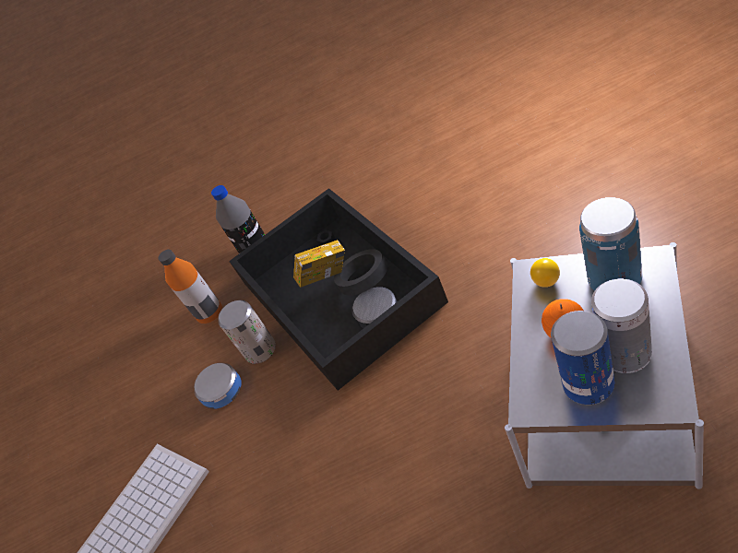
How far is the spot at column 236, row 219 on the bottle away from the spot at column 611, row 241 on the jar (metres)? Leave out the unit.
0.799
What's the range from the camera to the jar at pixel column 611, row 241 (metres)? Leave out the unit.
0.969
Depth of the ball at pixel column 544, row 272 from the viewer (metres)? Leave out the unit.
1.071
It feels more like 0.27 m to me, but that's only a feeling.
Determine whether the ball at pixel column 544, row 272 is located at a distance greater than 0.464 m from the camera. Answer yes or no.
Yes
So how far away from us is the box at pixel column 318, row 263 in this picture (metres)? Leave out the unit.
1.389
